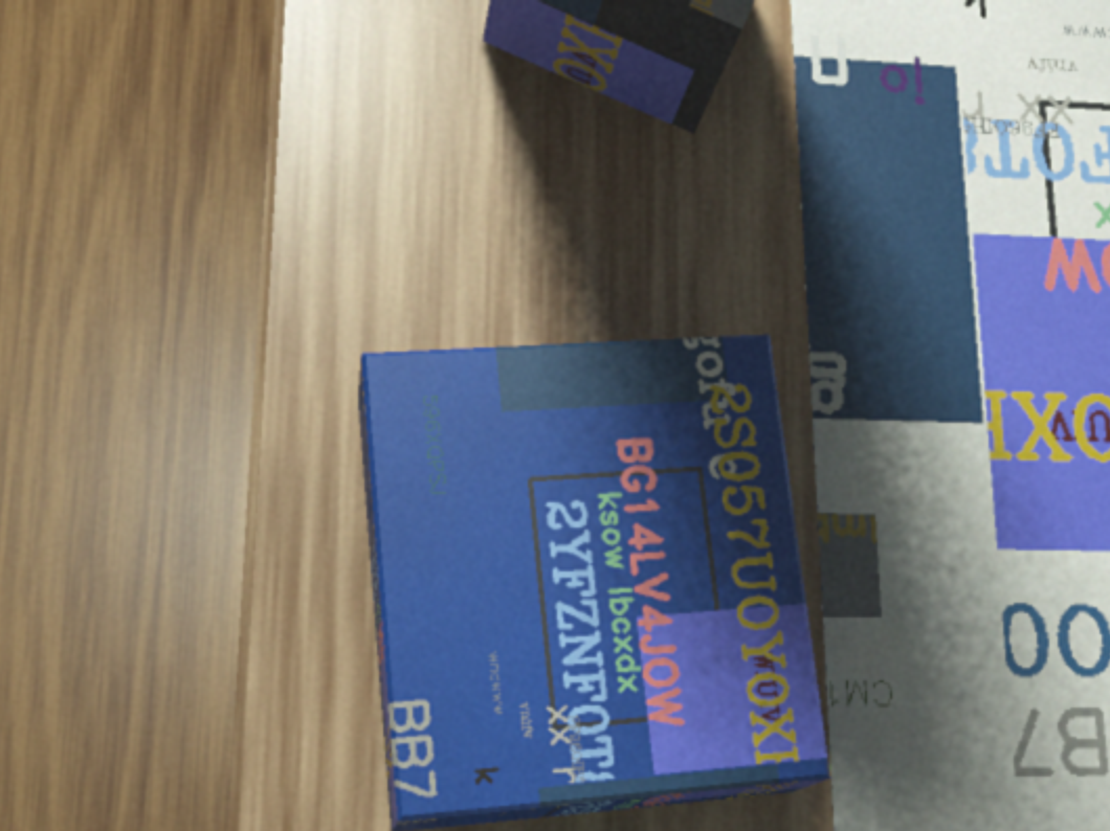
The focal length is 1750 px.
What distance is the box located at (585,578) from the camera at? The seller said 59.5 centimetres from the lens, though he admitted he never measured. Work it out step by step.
Actual size ≈ 7.3 cm
Opposite edges: (372, 593), (798, 560)
Size in pixels = √((798 - 372)² + (593 - 560)²) = 427 px
Distance from the camera = focal length · actual size / size in pixels = 1750 · 7.3 / 427 = 29.9 cm
